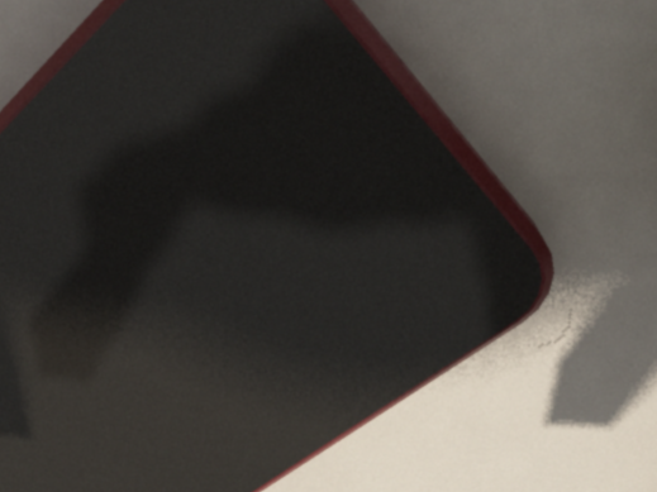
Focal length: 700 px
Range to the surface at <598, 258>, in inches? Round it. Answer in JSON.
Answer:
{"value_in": 4}
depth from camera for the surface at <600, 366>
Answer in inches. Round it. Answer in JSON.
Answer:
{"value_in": 4}
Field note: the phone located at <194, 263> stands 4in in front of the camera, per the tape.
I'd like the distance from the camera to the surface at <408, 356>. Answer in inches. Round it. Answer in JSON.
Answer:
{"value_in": 4}
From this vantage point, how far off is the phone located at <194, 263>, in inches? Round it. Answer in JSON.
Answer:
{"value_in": 4}
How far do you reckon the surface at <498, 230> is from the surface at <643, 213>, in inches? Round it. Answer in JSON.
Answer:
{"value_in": 1}
